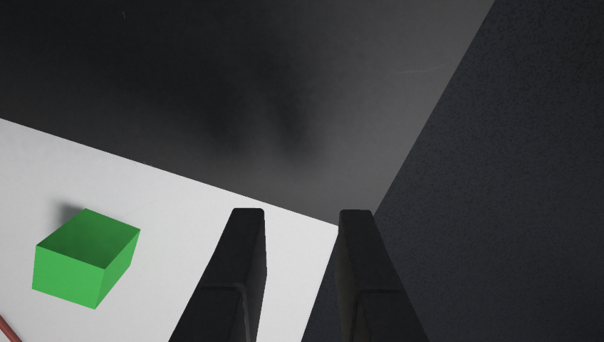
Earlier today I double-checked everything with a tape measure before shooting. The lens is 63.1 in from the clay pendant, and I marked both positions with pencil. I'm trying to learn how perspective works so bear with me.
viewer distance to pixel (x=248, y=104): 4.9 in
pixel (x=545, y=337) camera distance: 50.6 in
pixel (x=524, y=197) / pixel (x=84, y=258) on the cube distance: 48.2 in
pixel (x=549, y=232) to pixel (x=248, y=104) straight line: 52.7 in
